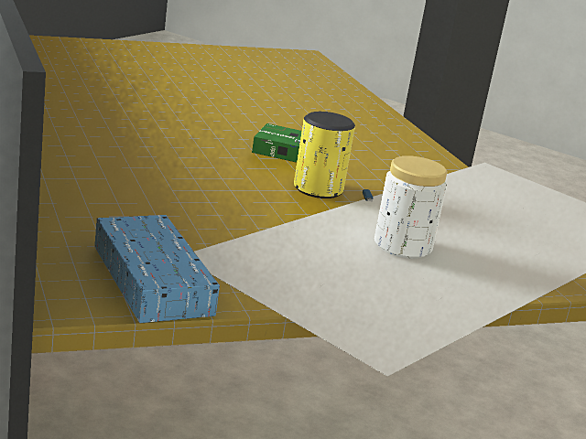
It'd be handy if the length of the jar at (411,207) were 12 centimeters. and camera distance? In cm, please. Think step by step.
True size: about 13.2 cm
Edges: (401, 257), (421, 157)
Apparent size = sqrt((421 - 401)^2 + (257 - 157)^2) = 102 px
Focal length: about 1020 px
Depth = focal length * true size / apparent size = 1020 * 13.2 / 102 = 132.0 cm
